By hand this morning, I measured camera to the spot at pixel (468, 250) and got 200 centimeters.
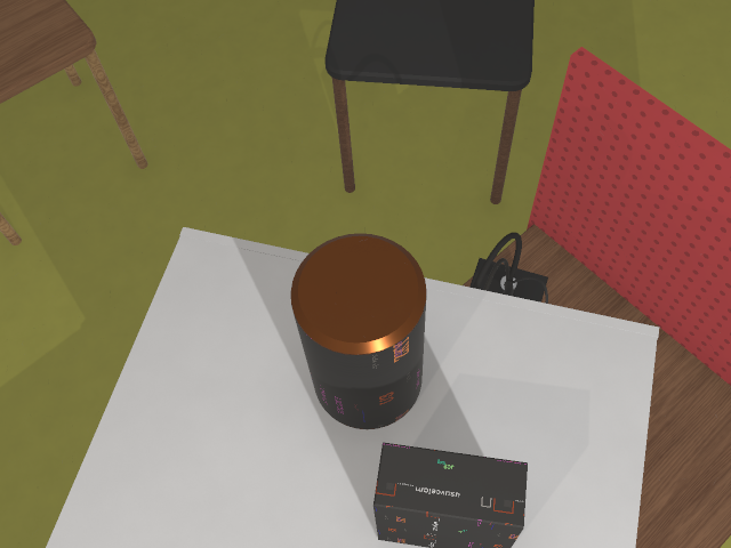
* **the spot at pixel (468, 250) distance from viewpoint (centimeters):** 200
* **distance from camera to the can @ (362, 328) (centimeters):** 37.5
